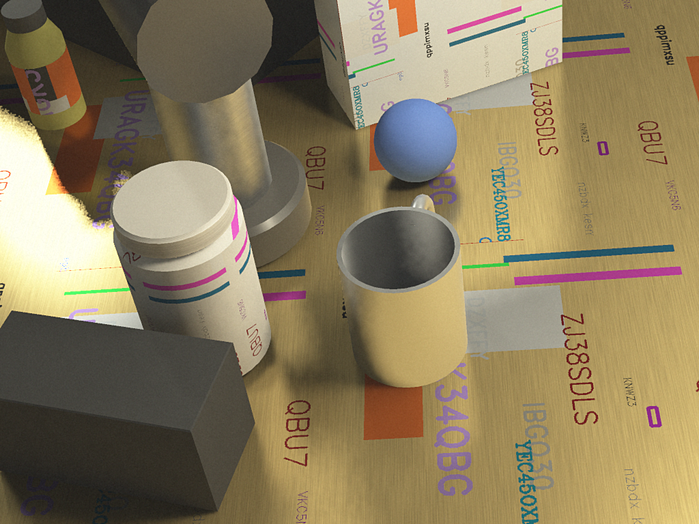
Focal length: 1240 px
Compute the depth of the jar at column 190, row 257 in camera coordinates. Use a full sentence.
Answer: Seen from the camera, the jar at column 190, row 257 lies at a depth of 0.671 m.
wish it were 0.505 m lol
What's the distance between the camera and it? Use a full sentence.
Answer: Relative to the camera, the jar at column 190, row 257 sits at a depth of 0.671 m.
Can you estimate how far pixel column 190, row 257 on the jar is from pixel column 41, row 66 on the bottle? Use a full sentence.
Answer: In the real scene, pixel column 41, row 66 on the bottle and pixel column 190, row 257 on the jar are separated by 0.311 m, point to point.
